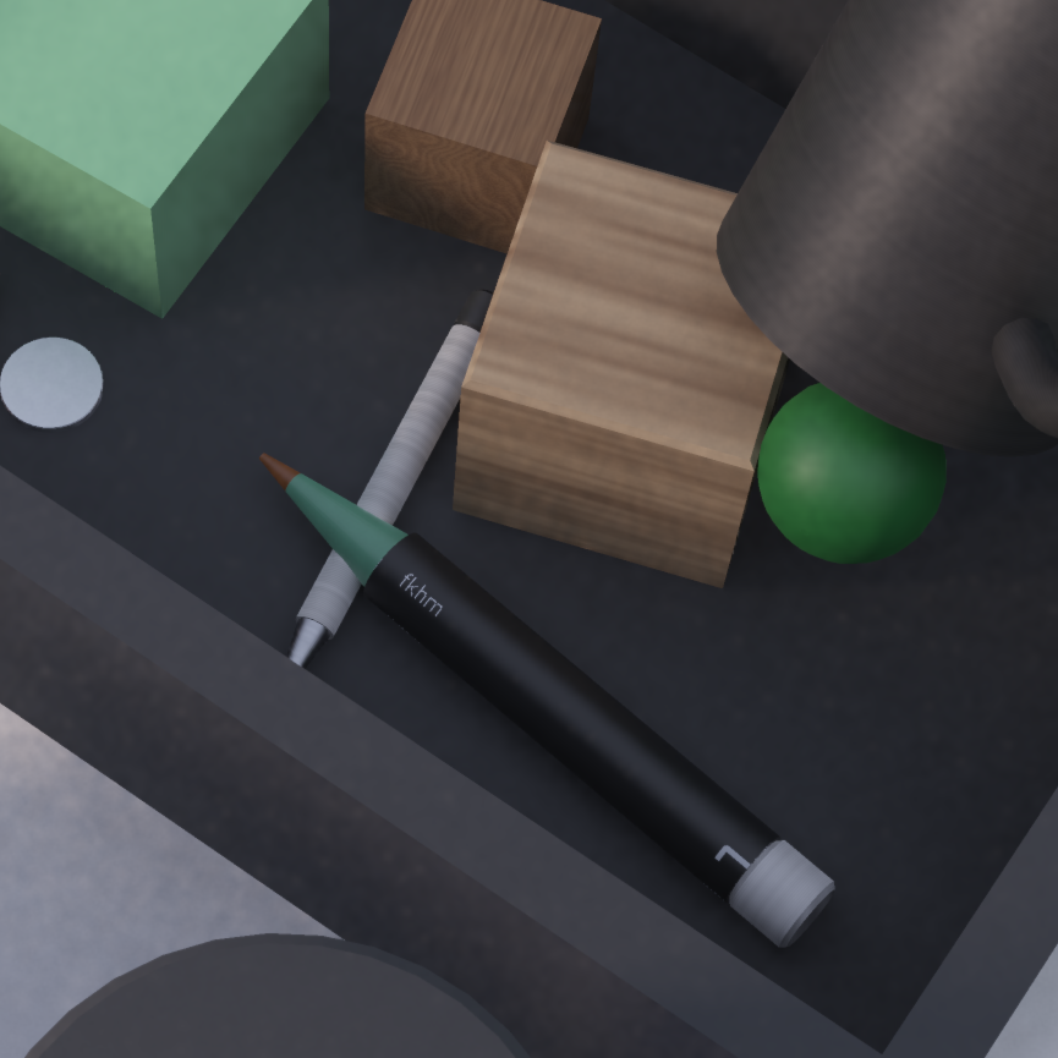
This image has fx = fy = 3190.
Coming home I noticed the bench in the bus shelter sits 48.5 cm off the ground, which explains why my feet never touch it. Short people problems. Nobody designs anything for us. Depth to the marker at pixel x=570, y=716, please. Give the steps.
True size ≈ 13.1 cm
Endpoints: (262, 454), (814, 921)
Size in pixels = √((814 - 262)² + (921 - 454)²) = 723 px
Depth = focal length × true size / size in pixels = 3190 × 13.1 / 723 = 57.8 cm
